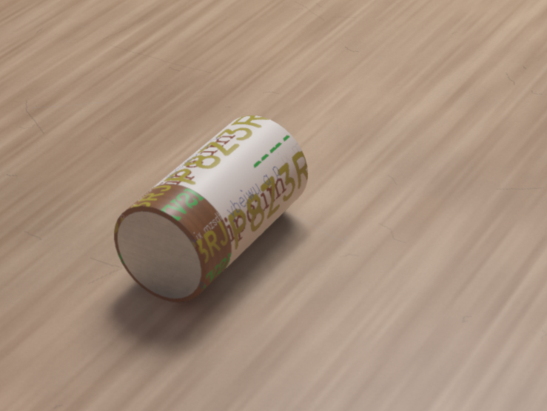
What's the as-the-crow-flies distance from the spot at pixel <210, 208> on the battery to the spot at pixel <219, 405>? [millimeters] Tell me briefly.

Roughly 61 mm.

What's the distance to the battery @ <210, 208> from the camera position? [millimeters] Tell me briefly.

404 mm, roughly.

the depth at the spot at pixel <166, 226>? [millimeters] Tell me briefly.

About 399 mm from the camera.

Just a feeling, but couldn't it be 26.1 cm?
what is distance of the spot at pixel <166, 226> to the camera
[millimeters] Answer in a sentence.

Its depth is about 399 mm.

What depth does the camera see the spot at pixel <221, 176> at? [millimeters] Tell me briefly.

414 mm from the camera.

